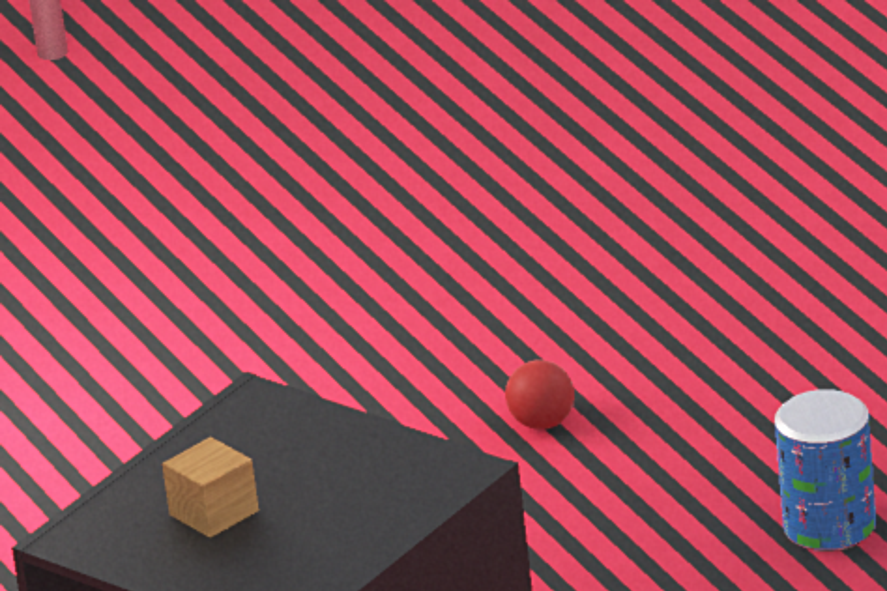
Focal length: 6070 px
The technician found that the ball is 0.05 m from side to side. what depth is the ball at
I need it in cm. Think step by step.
Real size = 5.0 cm (as stated)
Endpoints: (516, 370), (563, 418)
Size in pixels = √((563 - 516)² + (418 - 370)²) = 67 px
Depth = focal length × real size / size in pixels = 6070 × 5.0 / 67 = 453.0 cm
